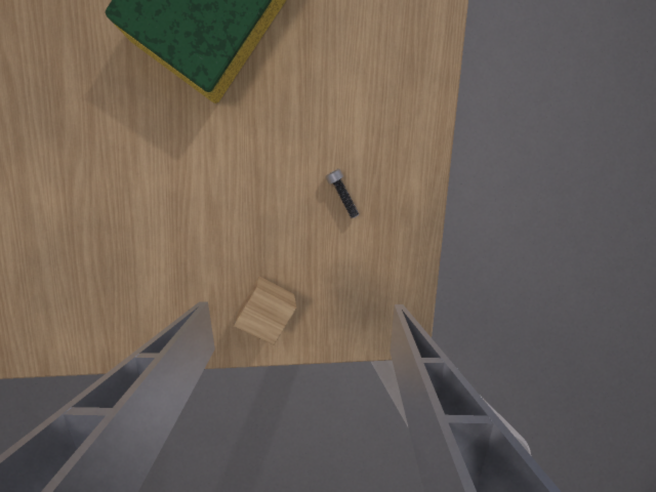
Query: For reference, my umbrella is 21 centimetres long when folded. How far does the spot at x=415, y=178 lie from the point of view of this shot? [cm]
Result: Somewhere near 24.1 centimetres.
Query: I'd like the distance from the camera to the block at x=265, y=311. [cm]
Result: I'd say 20.6 centimetres.
